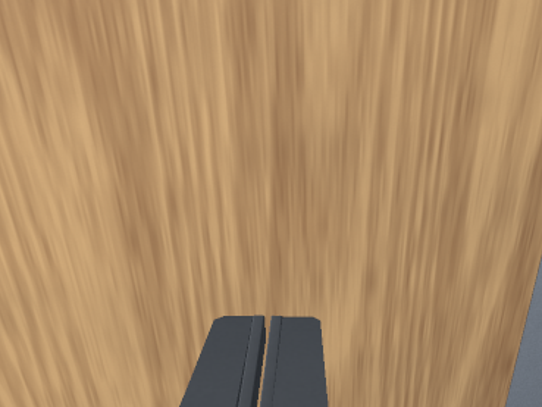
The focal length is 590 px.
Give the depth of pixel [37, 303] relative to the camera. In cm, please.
30.7 cm.

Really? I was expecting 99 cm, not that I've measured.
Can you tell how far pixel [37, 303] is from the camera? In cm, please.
I'd estimate 30.7 cm.

